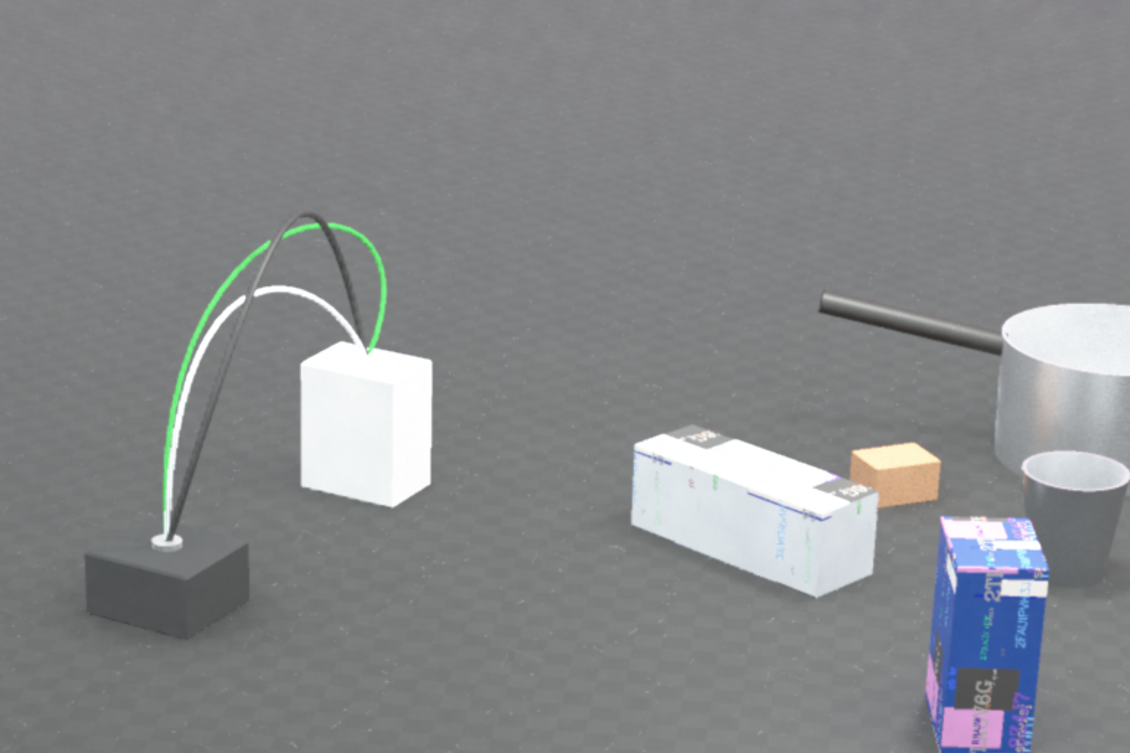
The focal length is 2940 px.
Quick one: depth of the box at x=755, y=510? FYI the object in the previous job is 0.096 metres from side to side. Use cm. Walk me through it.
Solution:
Actual size ≈ 10.2 cm
Edges: (733, 565), (773, 453)
Size in pixels = √((773 - 733)² + (565 - 453)²) = 119 px
Depth = focal length × actual size / size in pixels = 2940 × 10.2 / 119 = 252.0 cm
